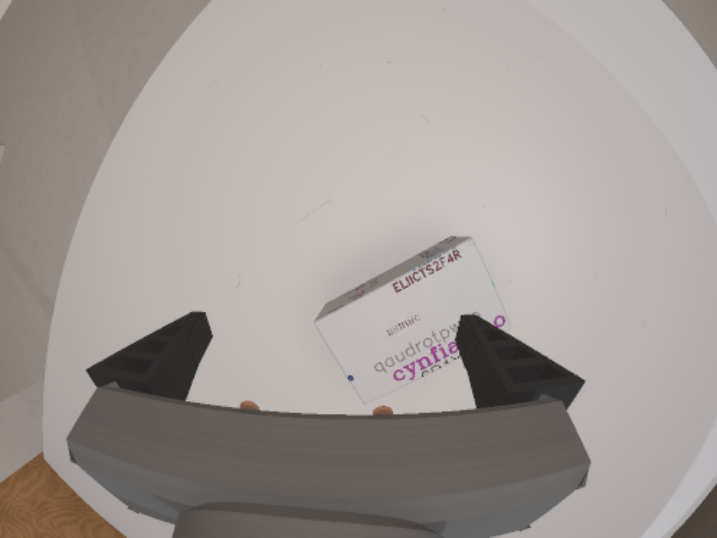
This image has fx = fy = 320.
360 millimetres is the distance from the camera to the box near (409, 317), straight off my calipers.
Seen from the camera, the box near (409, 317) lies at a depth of 360 millimetres.
